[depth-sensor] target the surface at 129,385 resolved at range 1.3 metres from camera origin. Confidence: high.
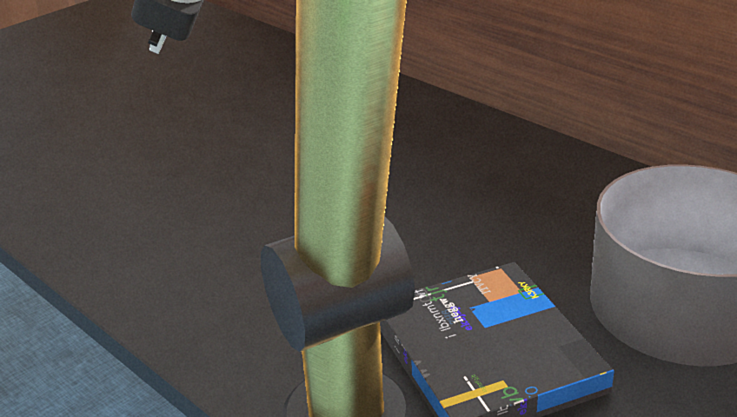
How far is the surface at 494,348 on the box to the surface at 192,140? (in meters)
0.39 metres
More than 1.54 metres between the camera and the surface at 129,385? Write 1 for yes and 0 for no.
0
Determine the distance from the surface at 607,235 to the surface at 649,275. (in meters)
0.04 metres
